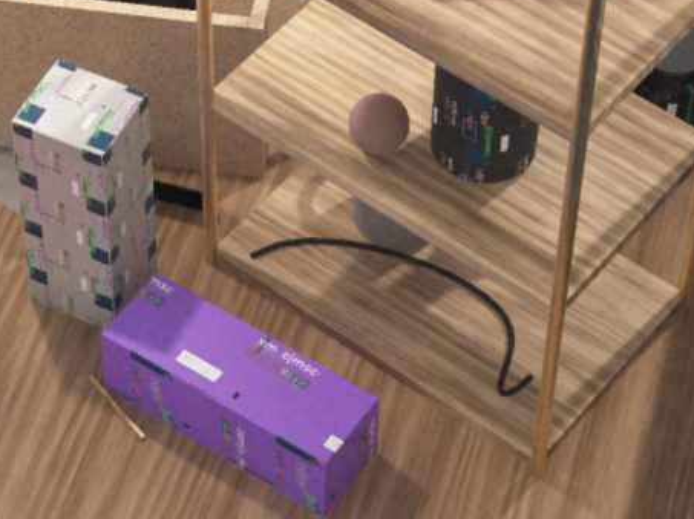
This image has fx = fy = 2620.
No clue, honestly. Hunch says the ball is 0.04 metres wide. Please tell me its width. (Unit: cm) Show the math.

Depth ≈ 179.4 cm
Endpoints: (348, 124), (409, 124)
Apparent size = 409 - 348 = 61 px
Actual size = depth × apparent size / focal length = 179.4 × 61 / 2620 = 4.2 cm
